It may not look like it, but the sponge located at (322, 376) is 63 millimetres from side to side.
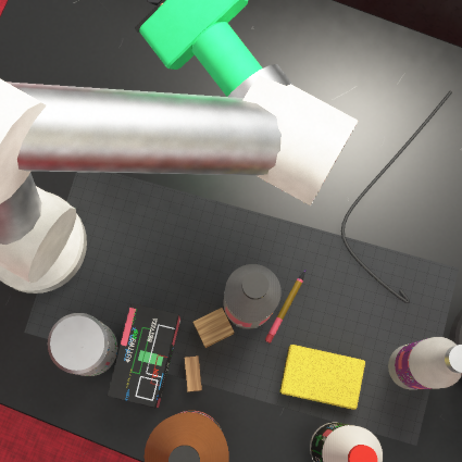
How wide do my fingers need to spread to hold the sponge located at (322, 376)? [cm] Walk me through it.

Physical size = 6.3 cm (from the question)
So the width is 6.3 cm.
